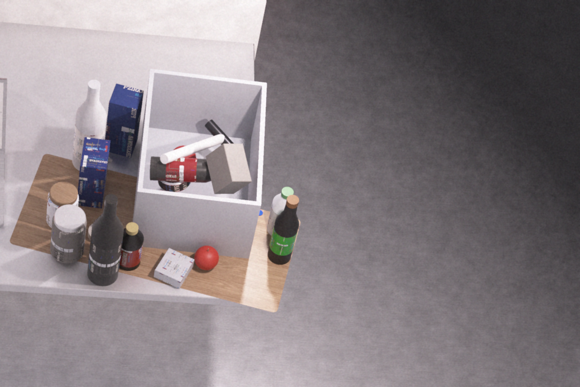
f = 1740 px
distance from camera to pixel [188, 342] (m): 5
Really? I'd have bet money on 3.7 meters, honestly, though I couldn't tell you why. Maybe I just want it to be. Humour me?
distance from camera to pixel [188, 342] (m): 5
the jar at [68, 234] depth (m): 4.2
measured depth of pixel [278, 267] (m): 4.4
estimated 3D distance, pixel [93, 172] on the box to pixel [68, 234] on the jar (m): 0.2
